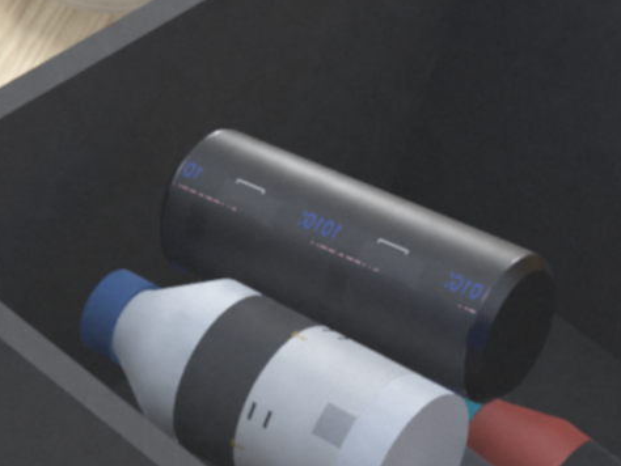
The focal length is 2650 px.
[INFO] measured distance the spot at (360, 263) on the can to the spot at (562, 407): 30.9 cm
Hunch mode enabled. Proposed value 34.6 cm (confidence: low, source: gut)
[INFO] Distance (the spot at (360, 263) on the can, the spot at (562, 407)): 30.9 cm
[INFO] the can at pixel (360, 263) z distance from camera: 87.5 cm
